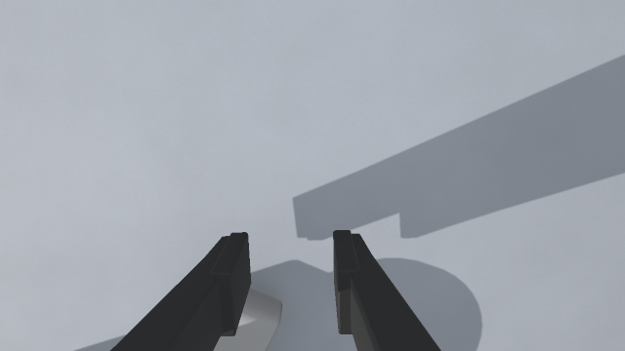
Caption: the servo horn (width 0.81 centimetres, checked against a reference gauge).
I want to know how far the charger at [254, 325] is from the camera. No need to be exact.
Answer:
16 centimetres
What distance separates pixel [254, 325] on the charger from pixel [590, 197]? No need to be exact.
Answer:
14 centimetres
